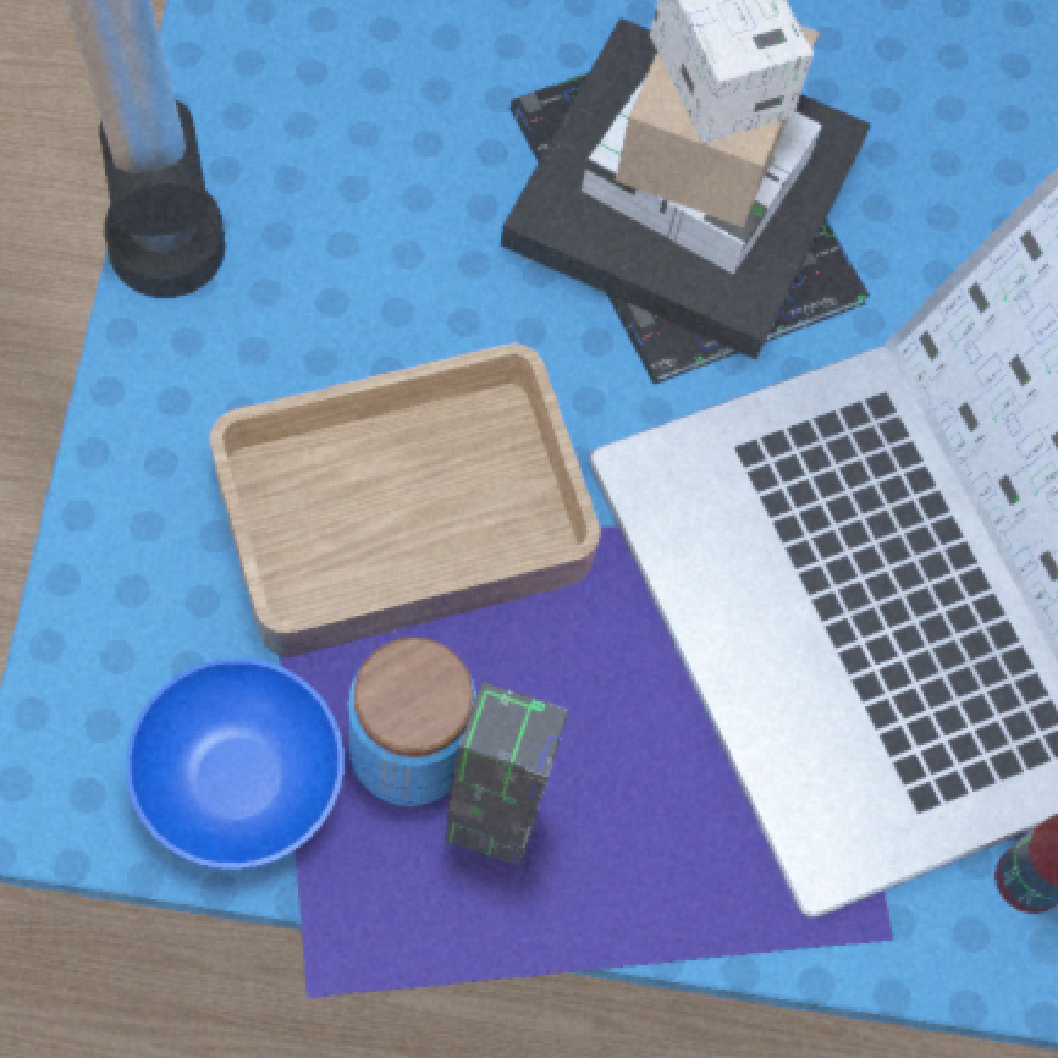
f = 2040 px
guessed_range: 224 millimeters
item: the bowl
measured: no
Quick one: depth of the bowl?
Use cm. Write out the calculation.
Real size ≈ 12.8 cm
Edges: (158, 839), (310, 687)
Size in pixels = sqrt((310 - 158)^2 + (839 - 687)^2) = 215 px
Distance from the camera = focal length * real size / size in pixels = 2040 * 12.8 / 215 = 121.5 cm
